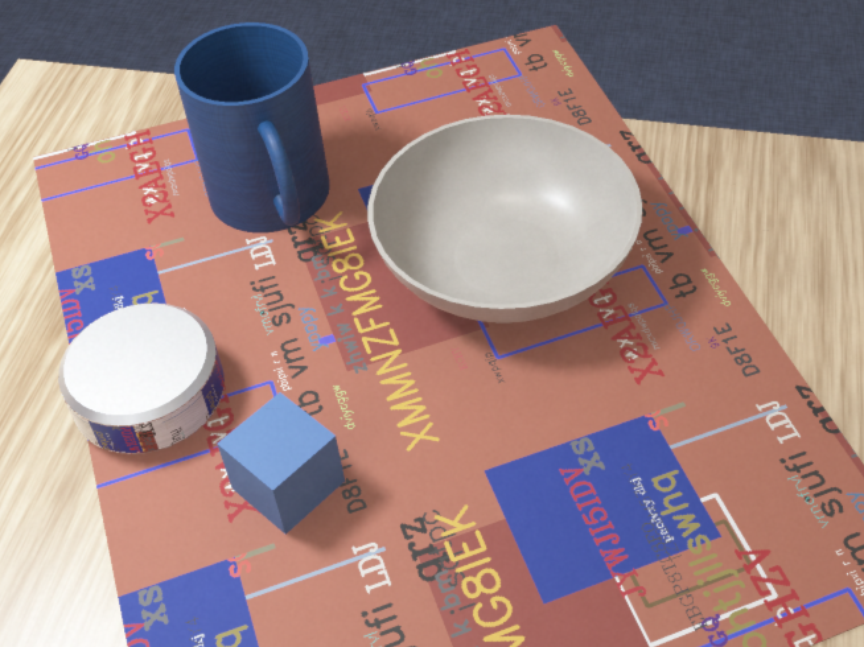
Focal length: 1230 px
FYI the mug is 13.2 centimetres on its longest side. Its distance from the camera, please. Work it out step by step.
Real size = 13.2 cm (given)
Opposite edges: (233, 24), (274, 231)
Size in the image = sqrt((274 - 233)^2 + (231 - 24)^2) = 211 px
Distance = focal length * real size / size in the image = 1230 * 13.2 / 211 = 76.9 cm
